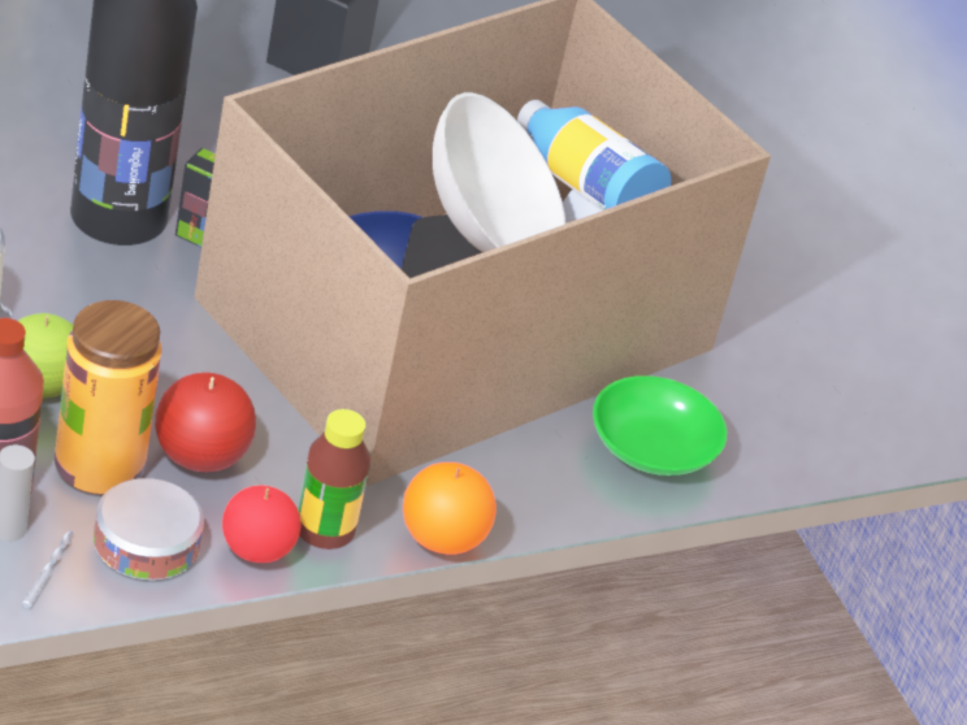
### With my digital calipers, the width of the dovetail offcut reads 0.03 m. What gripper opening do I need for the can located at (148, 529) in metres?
Approximately 0.08 m.

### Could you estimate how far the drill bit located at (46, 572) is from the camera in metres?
Approximately 2.33 m.

